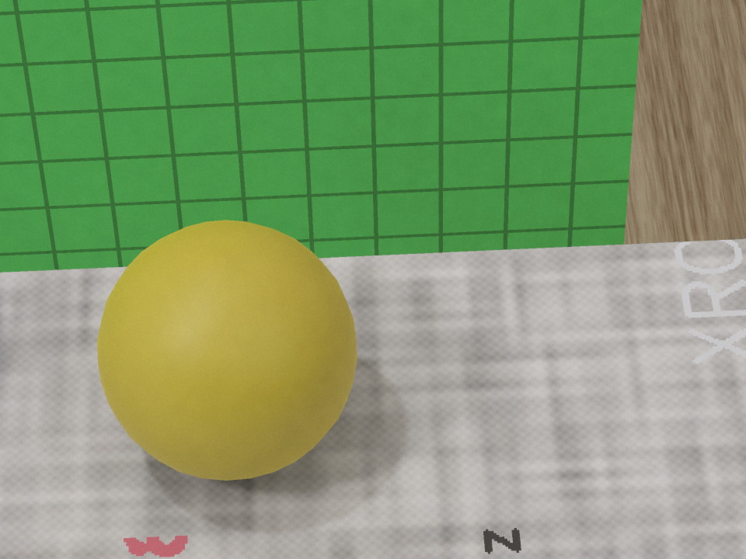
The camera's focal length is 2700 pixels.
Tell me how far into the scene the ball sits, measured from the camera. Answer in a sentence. It's about 56 cm away.
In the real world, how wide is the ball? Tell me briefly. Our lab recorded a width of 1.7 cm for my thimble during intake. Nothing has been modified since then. About 5.6 cm across.
